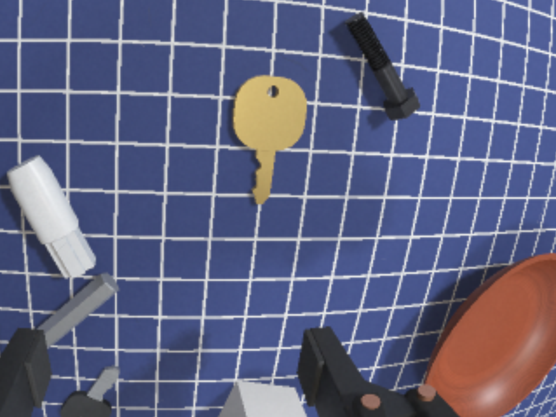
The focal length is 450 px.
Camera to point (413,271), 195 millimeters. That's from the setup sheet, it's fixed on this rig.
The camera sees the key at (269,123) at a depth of 151 millimeters.
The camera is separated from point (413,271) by 195 millimeters.
